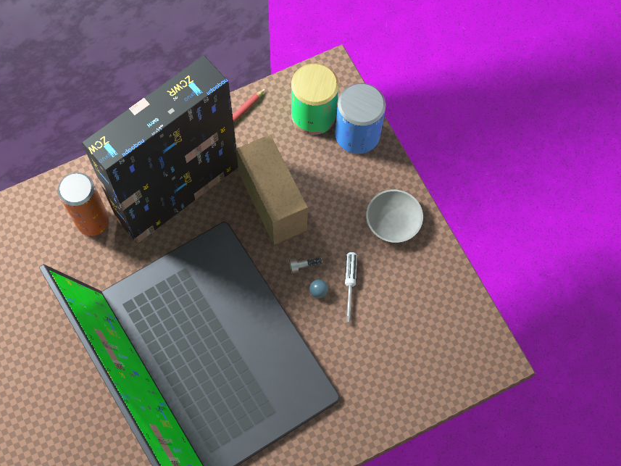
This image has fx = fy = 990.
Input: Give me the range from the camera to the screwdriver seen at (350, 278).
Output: 1.52 meters
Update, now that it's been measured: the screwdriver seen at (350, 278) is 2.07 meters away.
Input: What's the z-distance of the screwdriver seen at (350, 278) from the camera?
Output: 2.07 meters
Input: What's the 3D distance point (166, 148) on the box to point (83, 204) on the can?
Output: 0.23 meters
